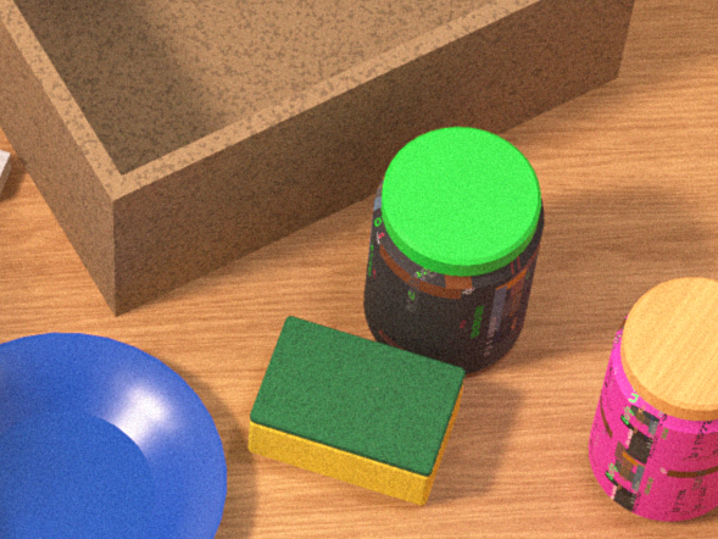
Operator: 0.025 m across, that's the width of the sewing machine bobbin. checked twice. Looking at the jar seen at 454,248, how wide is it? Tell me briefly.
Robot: The width across the jar seen at 454,248 works out to 0.08 m.
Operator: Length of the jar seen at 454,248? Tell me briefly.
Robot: The true length of the jar seen at 454,248, not its pixel size, is 0.12 m.
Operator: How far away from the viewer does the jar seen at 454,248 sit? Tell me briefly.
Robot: In camera coordinates, the jar seen at 454,248 has a depth of 1.62 m.
